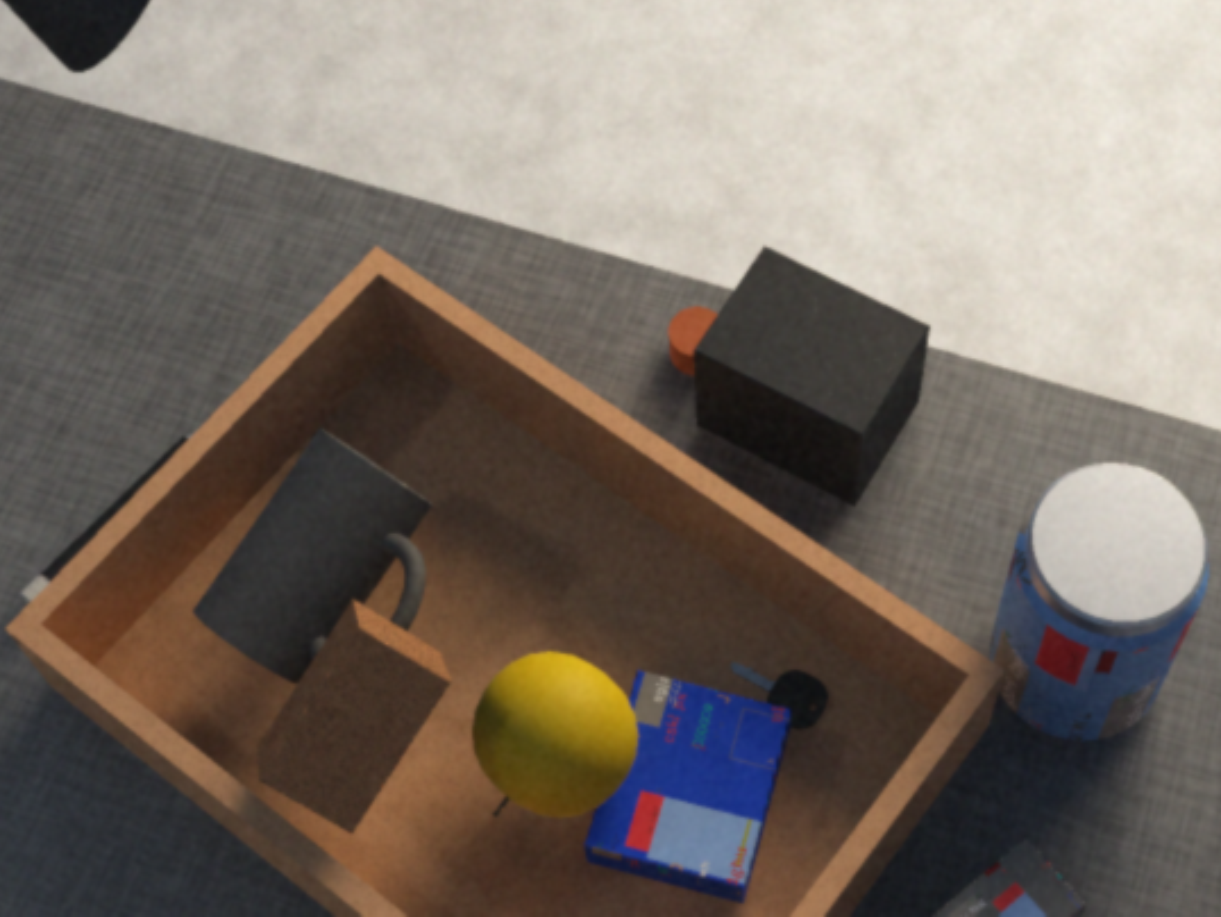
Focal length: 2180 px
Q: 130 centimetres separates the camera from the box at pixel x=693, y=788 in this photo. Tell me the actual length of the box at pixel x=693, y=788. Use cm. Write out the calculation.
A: Distance ≈ 130.0 cm (as stated)
Edges: (662, 882), (712, 691)
Size in the image = √((712 − 662)² + (882 − 691)²) = 197 px
True size = distance × size in the image ÷ focal length = 130.0 × 197 ÷ 2180 = 11.7 cm
